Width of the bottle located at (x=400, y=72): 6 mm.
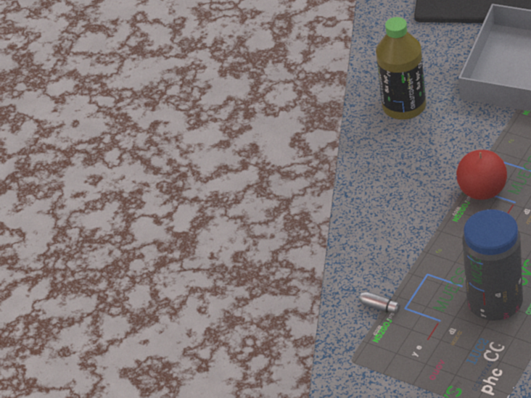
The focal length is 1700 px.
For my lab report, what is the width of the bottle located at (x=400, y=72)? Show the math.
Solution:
6 mm can't be right, so I'll go by the picture.
Depth ≈ 241.5 cm
Opposite edges: (378, 70), (422, 66)
Apparent size = sqrt((422 - 378)^2 + (70 - 66)^2) = 44 px
Actual size = depth * apparent size / focal length = 241.5 * 44 / 1700 = 6.3 cm
